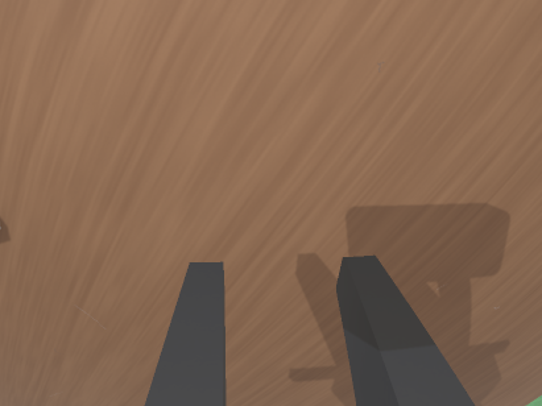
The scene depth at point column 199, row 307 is 3 in.
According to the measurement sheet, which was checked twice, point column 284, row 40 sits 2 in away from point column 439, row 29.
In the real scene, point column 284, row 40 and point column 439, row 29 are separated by 2 in, point to point.
